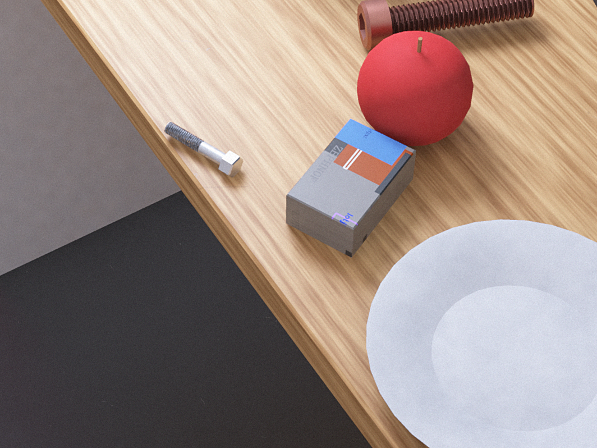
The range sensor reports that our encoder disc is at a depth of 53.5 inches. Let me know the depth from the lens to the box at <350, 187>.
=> Around 33.6 inches.
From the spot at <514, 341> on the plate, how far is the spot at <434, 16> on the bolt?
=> Around 9.1 inches.
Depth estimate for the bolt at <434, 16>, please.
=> Around 37.2 inches.
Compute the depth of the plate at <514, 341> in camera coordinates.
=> Around 32.3 inches.
